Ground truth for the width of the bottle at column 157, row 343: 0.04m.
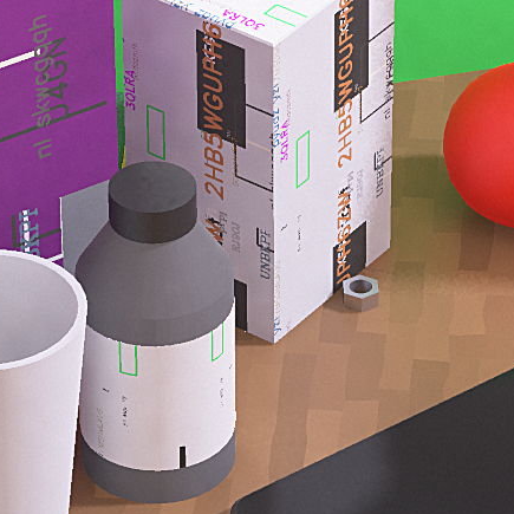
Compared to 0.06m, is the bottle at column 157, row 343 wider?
No.

